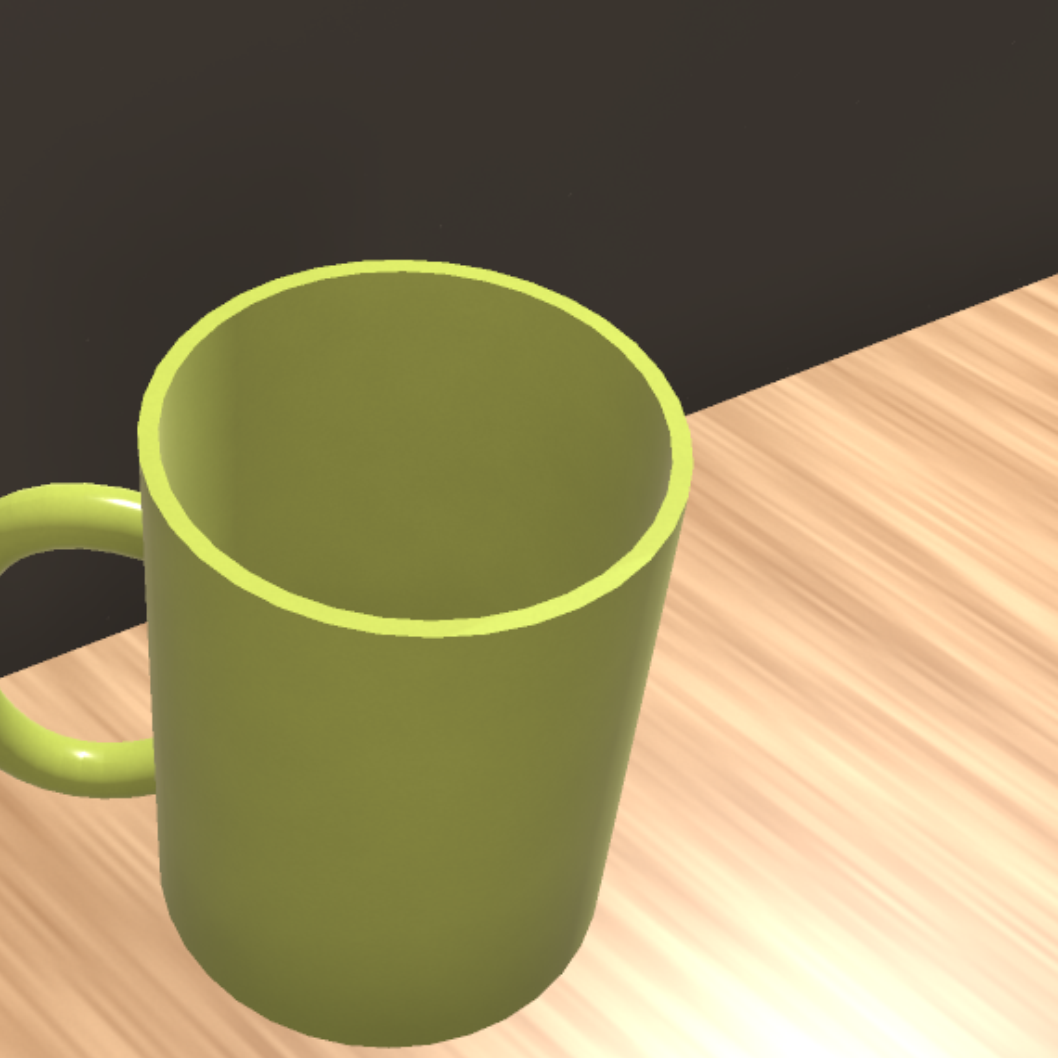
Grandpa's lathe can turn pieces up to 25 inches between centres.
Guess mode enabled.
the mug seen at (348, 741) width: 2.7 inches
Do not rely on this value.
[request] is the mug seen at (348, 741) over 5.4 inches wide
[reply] No.
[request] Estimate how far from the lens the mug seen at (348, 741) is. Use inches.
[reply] 11 inches.
